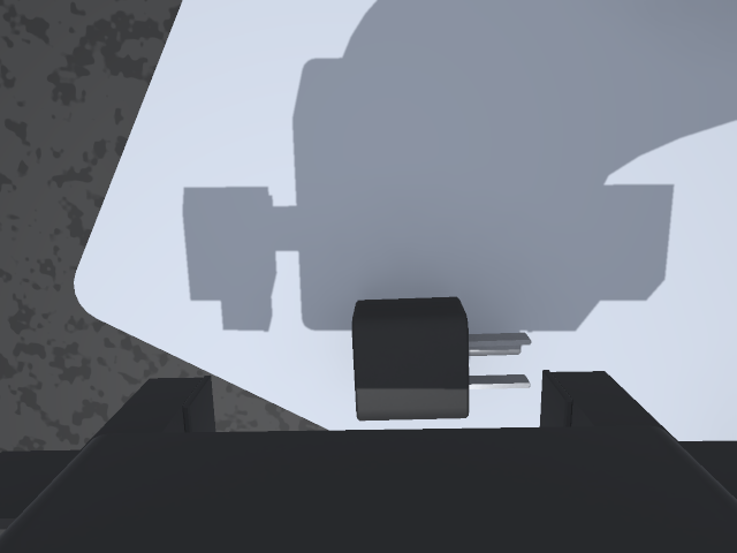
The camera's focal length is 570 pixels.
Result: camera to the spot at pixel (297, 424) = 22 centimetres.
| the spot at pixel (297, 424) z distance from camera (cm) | 22 |
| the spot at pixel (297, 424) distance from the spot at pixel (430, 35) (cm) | 15 |
